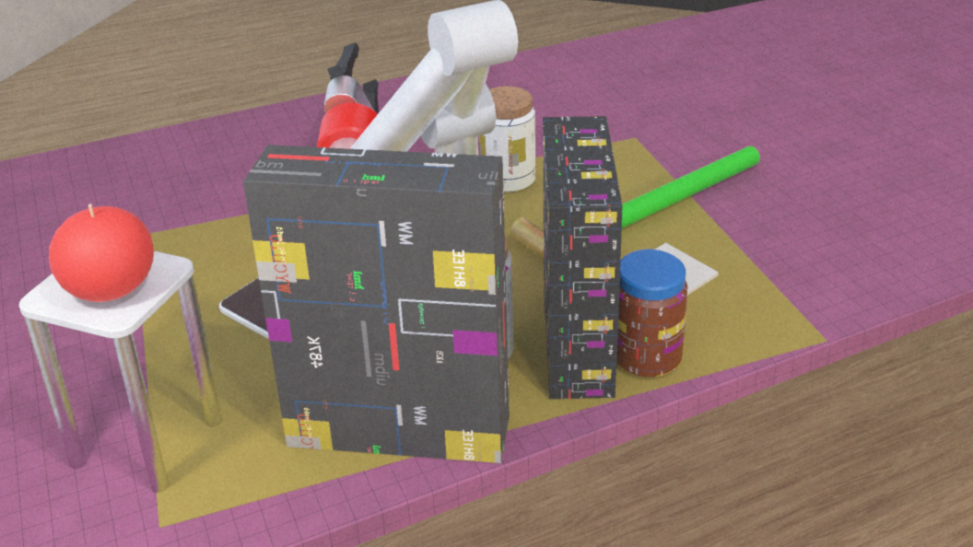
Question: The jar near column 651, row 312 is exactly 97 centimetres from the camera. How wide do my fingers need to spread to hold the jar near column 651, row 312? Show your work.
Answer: Distance = 97.0 cm (from the question)
Opposite edges: (618, 312), (684, 314)
Span in pixels = √((684 - 618)² + (314 - 312)²) = 66 px
Focal length ≈ 1060 px
Actual span = distance × span in pixels / focal length = 97.0 × 66 / 1060 = 6.0 cm
